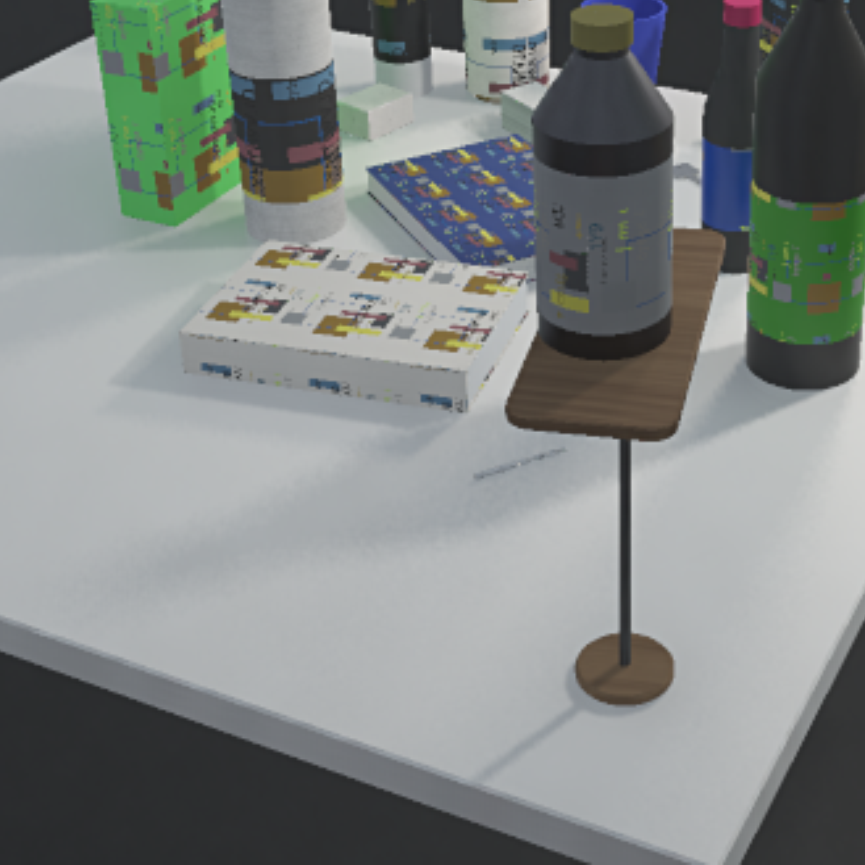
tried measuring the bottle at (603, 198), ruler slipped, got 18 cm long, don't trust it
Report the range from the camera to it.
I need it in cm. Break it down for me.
Actual size ≈ 17.5 cm
Endpoints: (602, 6), (602, 358)
Size in the image = 358 − 6 = 352 px
Focal length ≈ 1730 px
Distance from the camera = focal length × actual size / size in the image = 1730 × 17.5 / 352 = 86.0 cm
